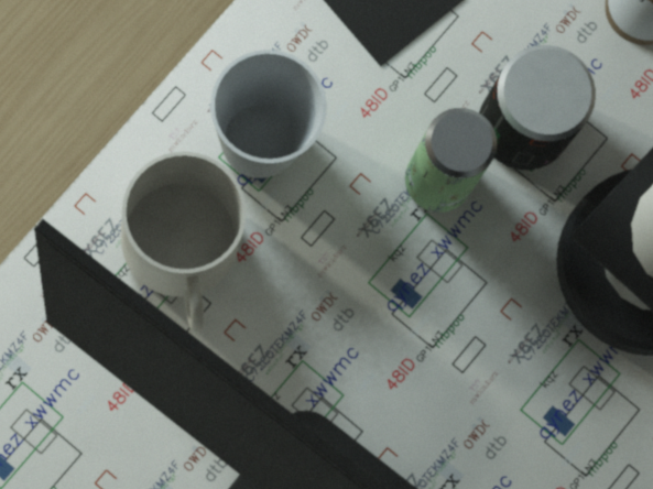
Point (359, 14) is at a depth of 2 m.
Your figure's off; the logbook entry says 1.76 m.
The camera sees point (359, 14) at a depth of 1.76 m.
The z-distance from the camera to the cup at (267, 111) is 1.74 m.
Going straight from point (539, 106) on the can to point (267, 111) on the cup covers 0.2 m.
